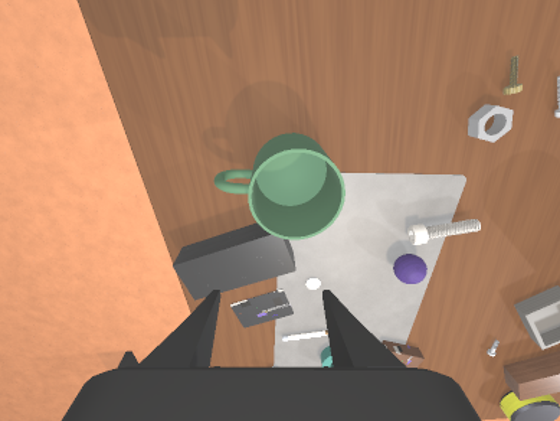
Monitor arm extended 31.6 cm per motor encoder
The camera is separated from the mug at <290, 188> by 32.5 cm.
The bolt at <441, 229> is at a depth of 34 cm.
